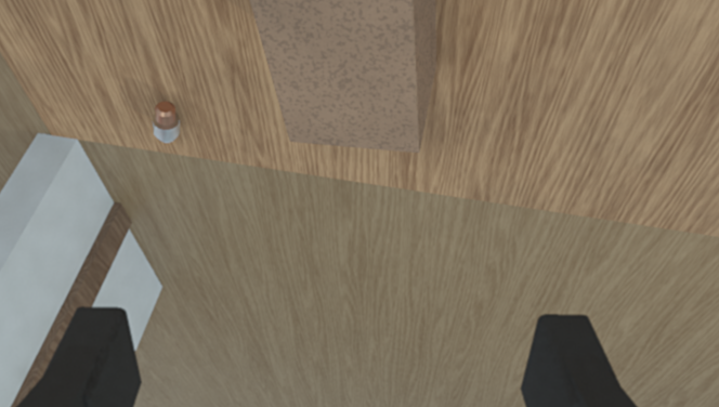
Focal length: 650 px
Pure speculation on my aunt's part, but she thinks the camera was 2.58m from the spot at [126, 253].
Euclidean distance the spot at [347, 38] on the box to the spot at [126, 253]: 1.95m.
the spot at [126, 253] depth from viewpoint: 2.07m.
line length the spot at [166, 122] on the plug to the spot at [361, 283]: 1.63m.
